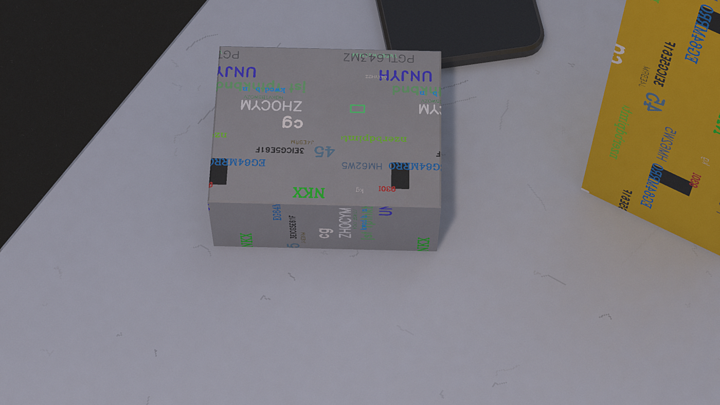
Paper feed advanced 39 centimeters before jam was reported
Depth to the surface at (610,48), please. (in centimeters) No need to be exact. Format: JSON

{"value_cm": 84}

